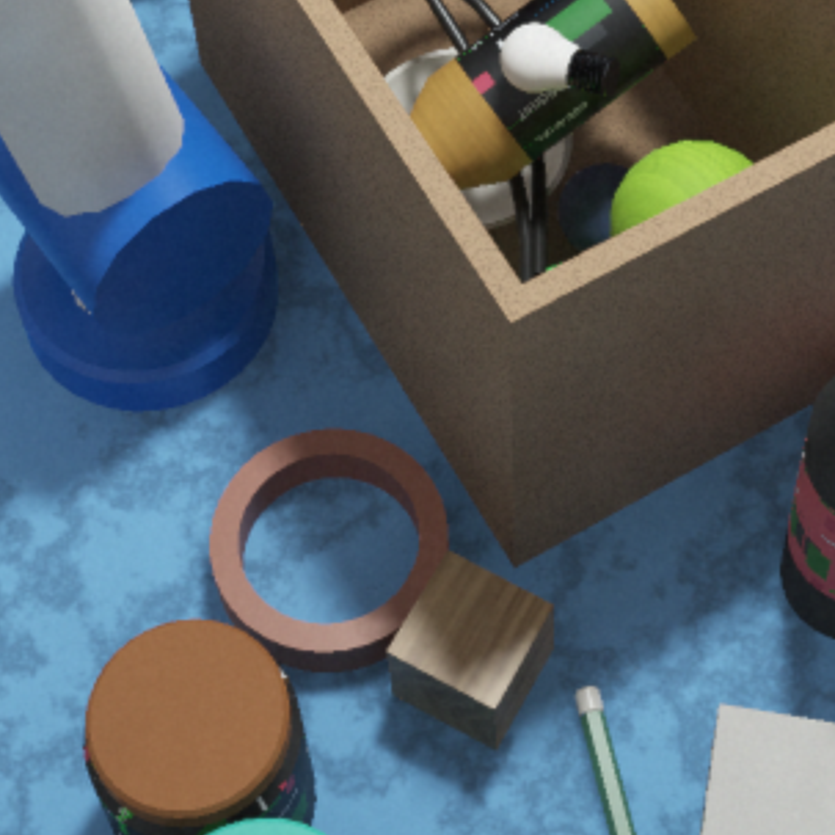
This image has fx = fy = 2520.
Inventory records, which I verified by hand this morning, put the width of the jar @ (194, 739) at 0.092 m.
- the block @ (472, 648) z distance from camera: 1.159 m
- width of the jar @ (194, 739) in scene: 0.092 m
